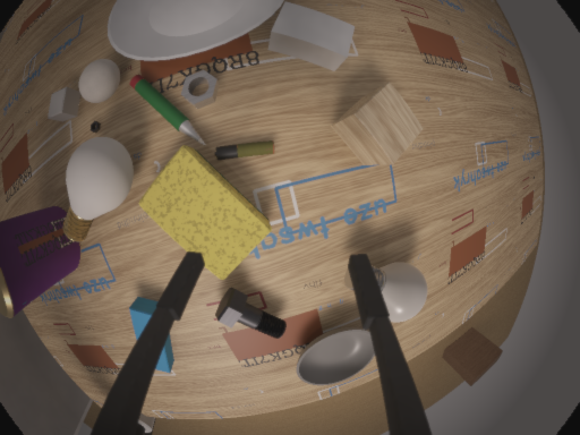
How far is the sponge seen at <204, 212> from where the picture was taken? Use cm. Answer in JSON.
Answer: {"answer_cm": 13.6}
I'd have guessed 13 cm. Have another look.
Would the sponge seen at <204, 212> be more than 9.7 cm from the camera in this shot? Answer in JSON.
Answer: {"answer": true}
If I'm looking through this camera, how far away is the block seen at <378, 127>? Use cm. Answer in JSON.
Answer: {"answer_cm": 12.7}
